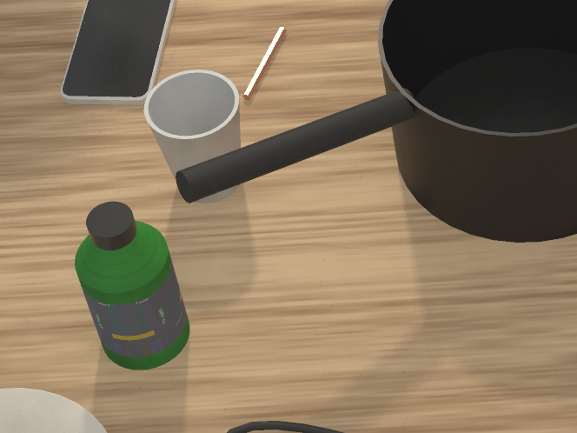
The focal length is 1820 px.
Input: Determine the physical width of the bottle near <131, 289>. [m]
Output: About 0.059 meters
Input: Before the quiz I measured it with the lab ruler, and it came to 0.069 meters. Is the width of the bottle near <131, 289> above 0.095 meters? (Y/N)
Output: N
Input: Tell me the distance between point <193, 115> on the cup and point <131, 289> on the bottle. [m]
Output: About 0.232 meters
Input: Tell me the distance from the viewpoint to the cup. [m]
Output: About 1.553 meters
